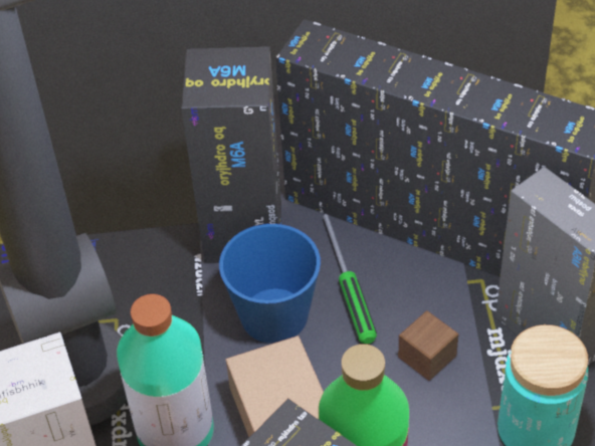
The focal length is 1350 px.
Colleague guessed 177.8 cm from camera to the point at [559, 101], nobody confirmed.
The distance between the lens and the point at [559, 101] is 111.7 cm.
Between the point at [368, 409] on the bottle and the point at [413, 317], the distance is 27.2 cm.
